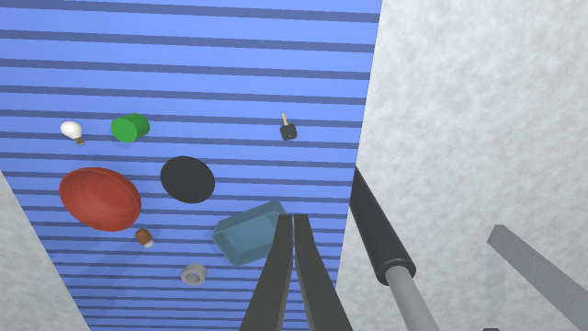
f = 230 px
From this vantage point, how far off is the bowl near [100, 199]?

44.9 cm

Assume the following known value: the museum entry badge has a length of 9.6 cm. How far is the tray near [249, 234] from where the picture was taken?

49.2 cm

